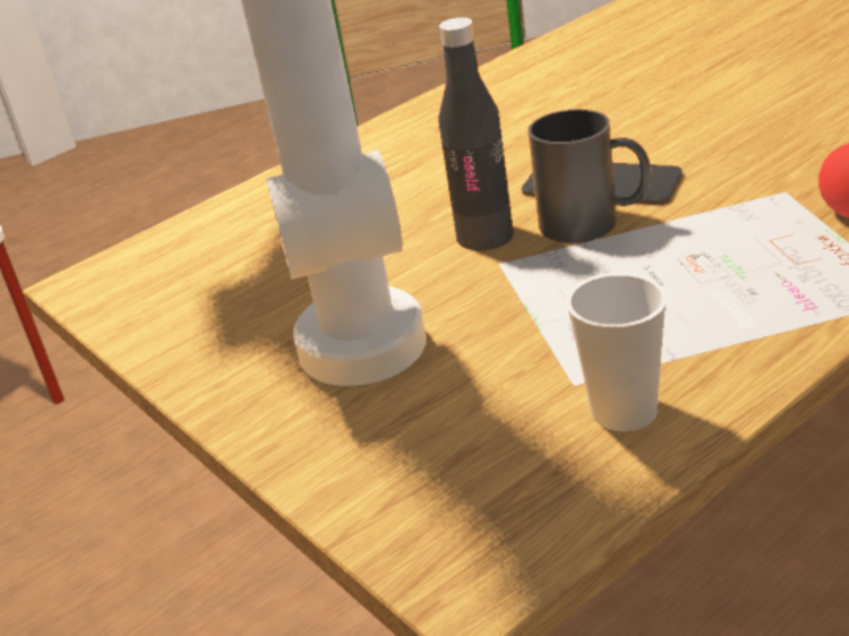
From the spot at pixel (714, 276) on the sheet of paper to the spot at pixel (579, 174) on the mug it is 157 millimetres.
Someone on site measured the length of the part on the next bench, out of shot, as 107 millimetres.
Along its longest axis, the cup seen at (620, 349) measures 120 millimetres.
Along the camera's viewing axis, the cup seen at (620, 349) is 794 millimetres out.
